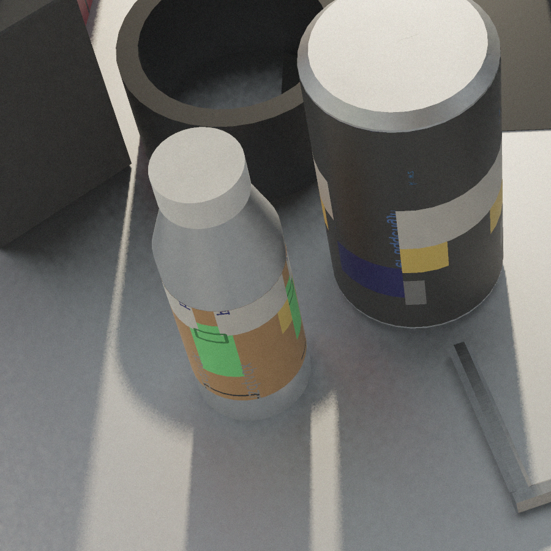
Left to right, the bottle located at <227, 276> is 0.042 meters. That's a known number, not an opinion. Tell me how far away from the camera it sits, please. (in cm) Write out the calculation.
Actual size ≈ 4.2 cm (from the question)
Endpoints: (164, 288), (288, 259)
Size in the image = sqrt((288 - 164)^2 + (288 - 259)^2) = 127 px
Focal length ≈ 1490 px
Depth = focal length * actual size / size in the image = 1490 * 4.2 / 127 = 49.3 cm
